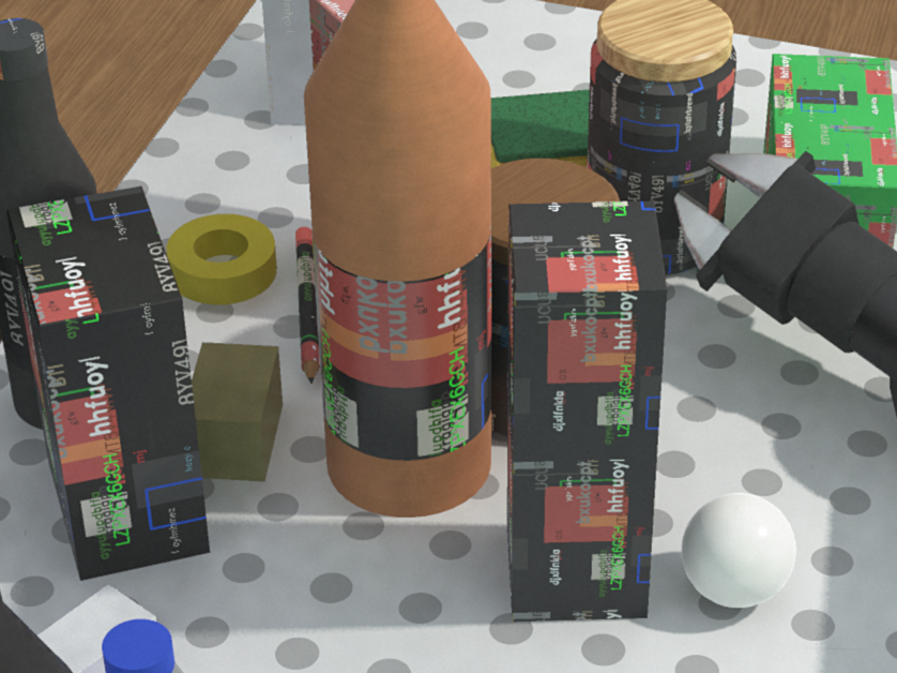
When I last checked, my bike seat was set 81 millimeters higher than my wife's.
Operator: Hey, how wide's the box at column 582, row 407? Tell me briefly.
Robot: Probably around 70 millimeters.
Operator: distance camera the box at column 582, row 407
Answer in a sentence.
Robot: The depth is 1094 millimeters.
